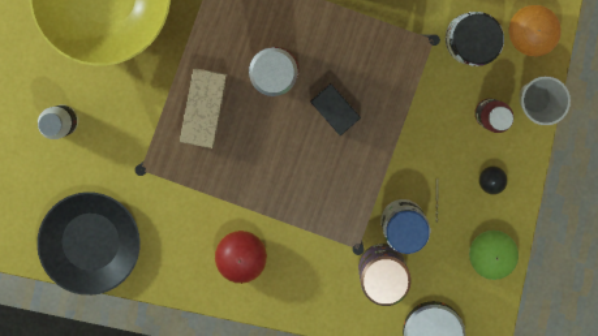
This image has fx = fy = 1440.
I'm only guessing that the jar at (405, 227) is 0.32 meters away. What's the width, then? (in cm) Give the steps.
Depth: about 189.4 cm
Edge pixels: (385, 233), (426, 219)
Apparent size = sqrt((426 - 385)^2 + (233 - 219)^2) = 43 px
Real size = depth * apparent size / focal length = 189.4 * 43 / 1440 = 5.7 cm
